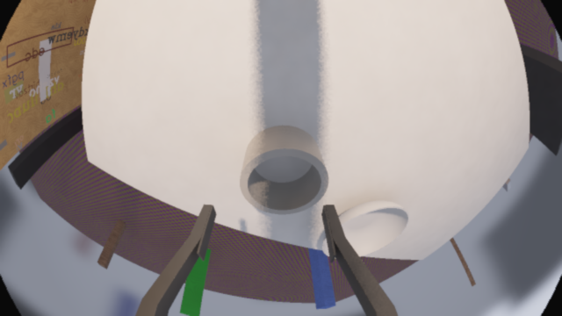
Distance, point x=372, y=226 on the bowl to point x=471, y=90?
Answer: About 11.9 in.
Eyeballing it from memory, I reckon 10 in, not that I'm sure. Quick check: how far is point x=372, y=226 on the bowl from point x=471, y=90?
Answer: About 11.9 in.
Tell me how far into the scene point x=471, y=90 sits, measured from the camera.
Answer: About 6.7 in.
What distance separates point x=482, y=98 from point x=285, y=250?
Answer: About 89.6 in.
